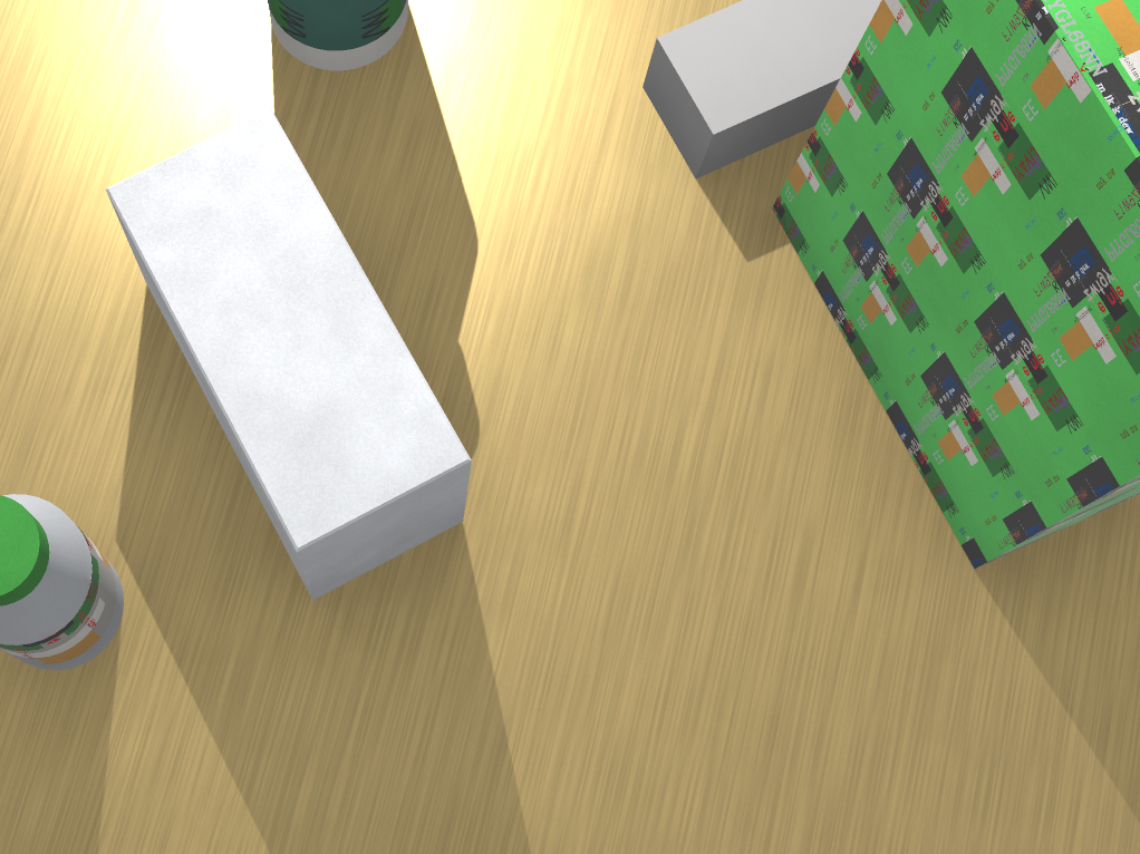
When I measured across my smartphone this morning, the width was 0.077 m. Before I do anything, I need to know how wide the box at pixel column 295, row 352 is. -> 0.06 m.
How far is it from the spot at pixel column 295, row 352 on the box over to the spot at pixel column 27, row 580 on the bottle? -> 0.103 m.
